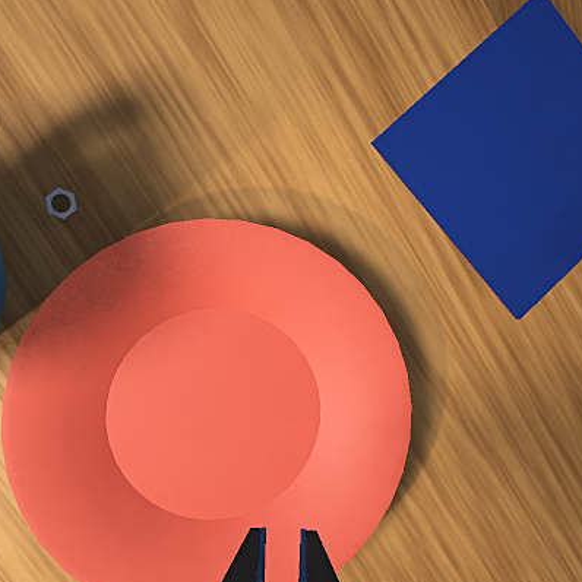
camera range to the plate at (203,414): 8.2 inches
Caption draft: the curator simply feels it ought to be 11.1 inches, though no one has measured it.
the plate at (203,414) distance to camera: 8.2 inches
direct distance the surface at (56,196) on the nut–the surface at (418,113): 5.5 inches
